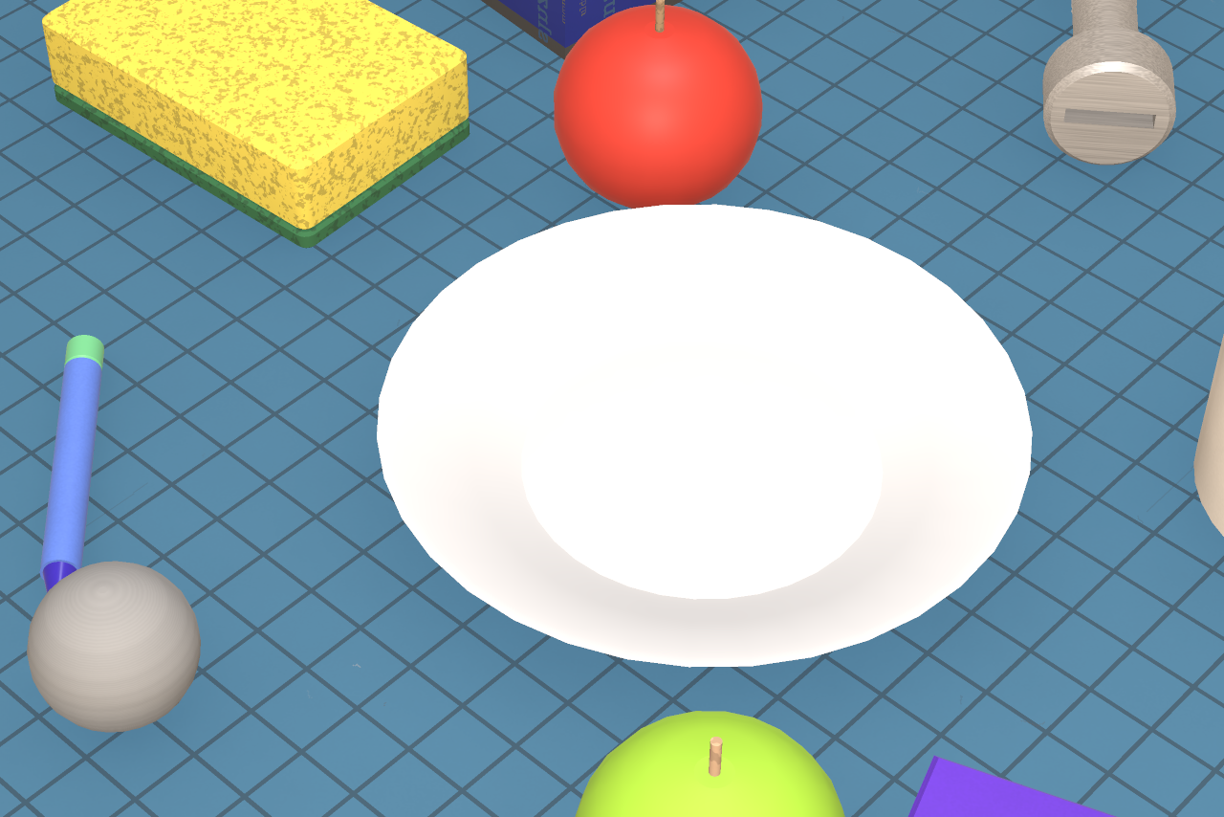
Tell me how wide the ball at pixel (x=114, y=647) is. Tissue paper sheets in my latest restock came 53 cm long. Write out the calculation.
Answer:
Distance from the camera ≈ 58.7 cm
Edge pixels: (28, 647), (200, 647)
Size in pixels = 200 − 28 = 172 px
Focal length ≈ 2550 px
Physical size = distance from the camera × size in pixels ÷ focal length = 58.7 × 172 ÷ 2550 = 4.0 cm
